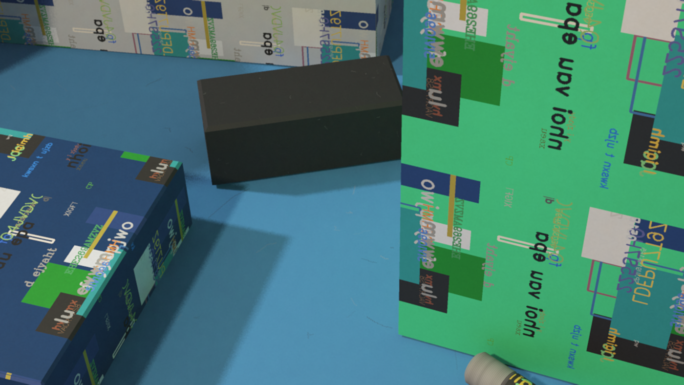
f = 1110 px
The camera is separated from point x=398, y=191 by 358 millimeters.
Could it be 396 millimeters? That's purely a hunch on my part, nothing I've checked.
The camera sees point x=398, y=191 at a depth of 358 millimeters.
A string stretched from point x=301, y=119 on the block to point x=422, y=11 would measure 116 millimeters.
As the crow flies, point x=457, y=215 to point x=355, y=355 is 58 millimeters.
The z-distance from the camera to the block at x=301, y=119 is 349 millimeters.
